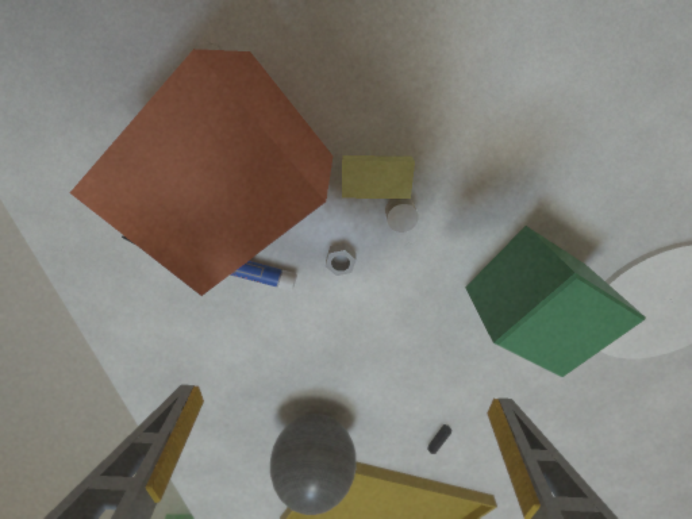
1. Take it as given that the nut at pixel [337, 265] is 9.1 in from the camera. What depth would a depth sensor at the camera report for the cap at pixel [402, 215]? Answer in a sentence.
In camera coordinates, the cap at pixel [402, 215] has a depth of 7.9 in.
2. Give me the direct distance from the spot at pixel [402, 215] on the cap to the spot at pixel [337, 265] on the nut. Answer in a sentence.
Measured in 3D, the distance from the spot at pixel [402, 215] on the cap to the spot at pixel [337, 265] on the nut is 2.4 in.
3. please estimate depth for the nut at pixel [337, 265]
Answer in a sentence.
The depth of the nut at pixel [337, 265] is 9.1 in.
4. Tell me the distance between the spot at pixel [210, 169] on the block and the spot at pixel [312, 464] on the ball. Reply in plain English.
Straight-line distance, the spot at pixel [210, 169] on the block to the spot at pixel [312, 464] on the ball: 9.6 in.
